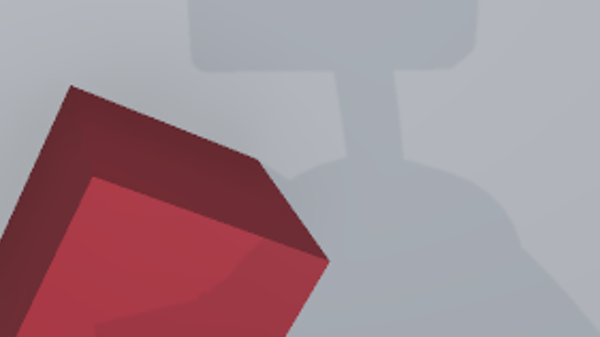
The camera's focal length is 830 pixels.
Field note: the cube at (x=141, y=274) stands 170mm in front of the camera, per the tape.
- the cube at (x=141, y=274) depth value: 170mm
